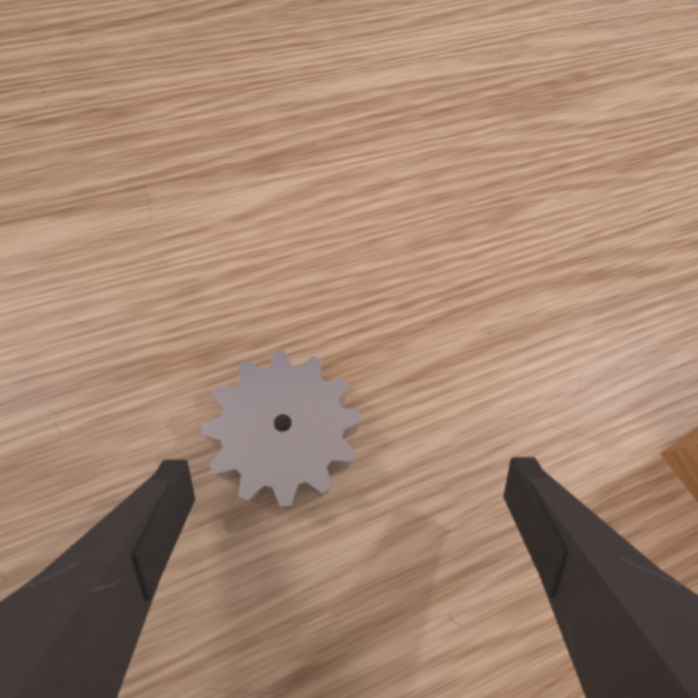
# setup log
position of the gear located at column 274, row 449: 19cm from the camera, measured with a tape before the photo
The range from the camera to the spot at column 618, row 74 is 36cm.
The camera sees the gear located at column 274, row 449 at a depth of 19cm.
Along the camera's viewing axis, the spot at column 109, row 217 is 26cm out.
